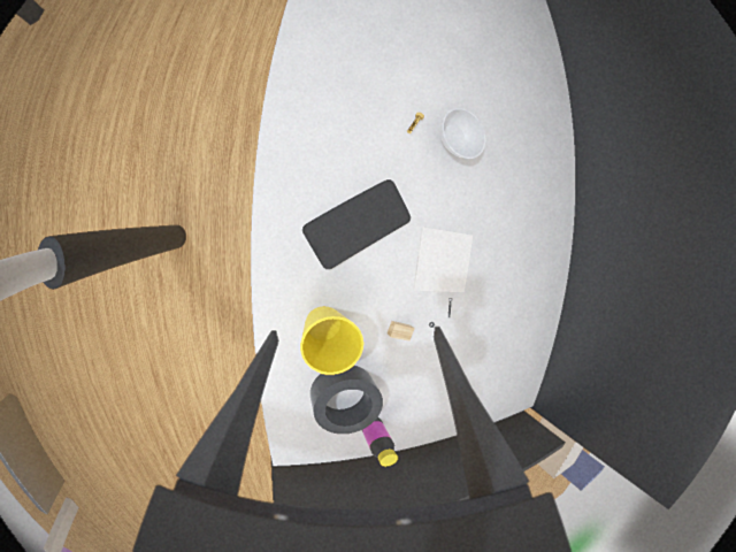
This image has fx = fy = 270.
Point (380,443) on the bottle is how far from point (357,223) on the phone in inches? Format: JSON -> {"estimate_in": 14}
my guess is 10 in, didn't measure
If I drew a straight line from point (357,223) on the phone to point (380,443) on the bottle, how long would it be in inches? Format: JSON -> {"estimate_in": 14}
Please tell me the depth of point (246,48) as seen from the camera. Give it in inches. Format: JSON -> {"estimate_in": 29.5}
